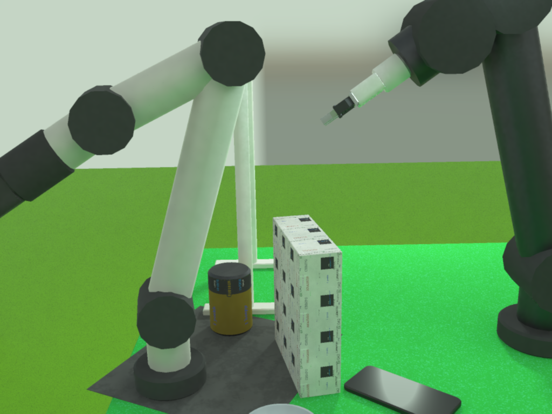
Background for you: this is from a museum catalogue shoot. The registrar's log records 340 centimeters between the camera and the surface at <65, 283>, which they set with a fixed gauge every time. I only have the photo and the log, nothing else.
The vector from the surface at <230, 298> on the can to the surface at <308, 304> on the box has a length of 26.7 centimeters.
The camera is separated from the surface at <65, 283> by 340 centimeters.
